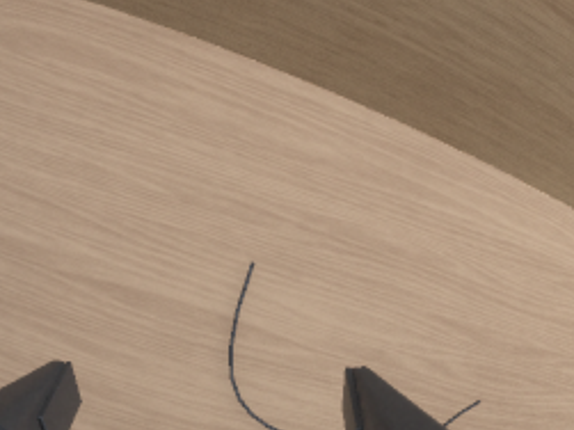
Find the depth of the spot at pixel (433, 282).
Around 0.467m
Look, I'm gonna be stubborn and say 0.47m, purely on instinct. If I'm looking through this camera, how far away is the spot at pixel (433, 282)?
Around 0.467m
